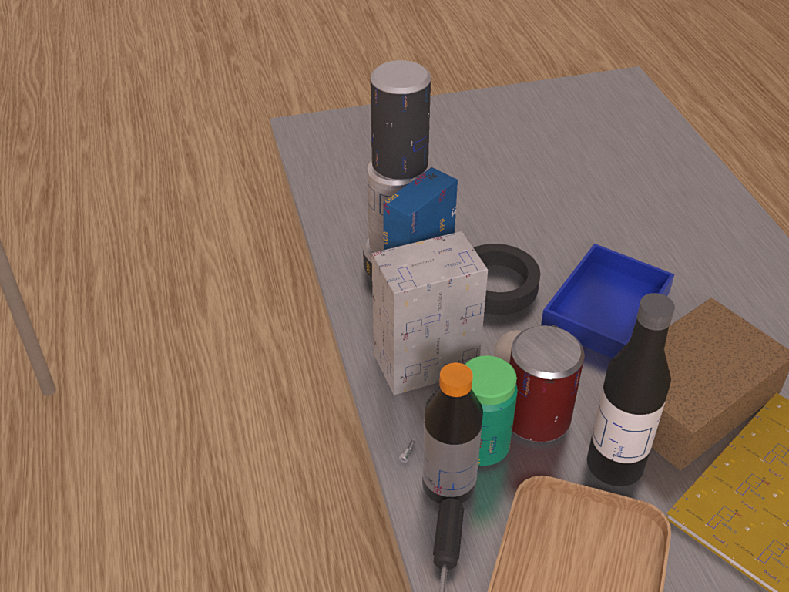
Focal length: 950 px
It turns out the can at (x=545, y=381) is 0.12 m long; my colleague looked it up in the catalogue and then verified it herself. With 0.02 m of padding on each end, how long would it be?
0.16 m

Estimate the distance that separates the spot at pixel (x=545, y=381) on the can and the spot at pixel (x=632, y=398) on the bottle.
0.092 m

